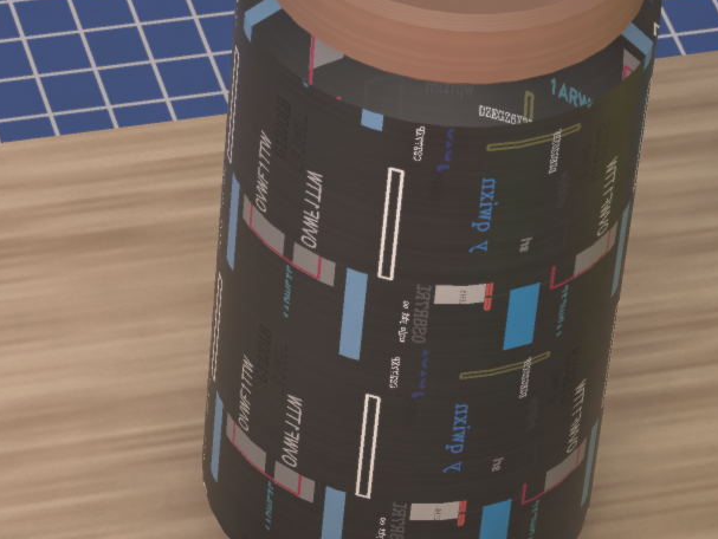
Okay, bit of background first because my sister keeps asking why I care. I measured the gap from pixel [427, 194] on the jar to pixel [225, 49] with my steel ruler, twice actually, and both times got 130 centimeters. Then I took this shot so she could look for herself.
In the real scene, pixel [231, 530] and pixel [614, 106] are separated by 13.7 centimeters, point to point.
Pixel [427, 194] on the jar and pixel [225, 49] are 130 centimeters apart.
